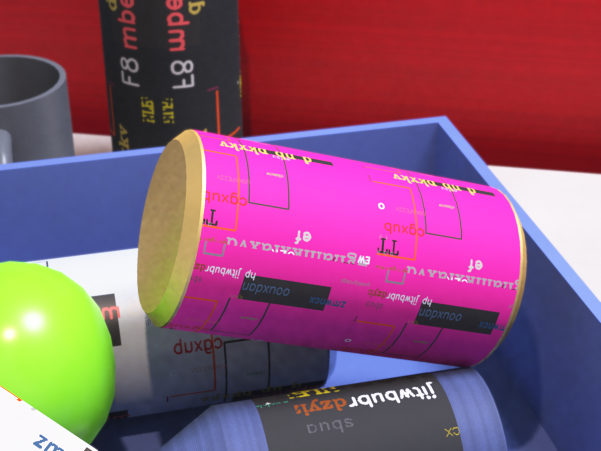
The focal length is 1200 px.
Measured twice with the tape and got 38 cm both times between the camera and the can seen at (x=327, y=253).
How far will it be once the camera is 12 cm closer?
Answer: 26 cm
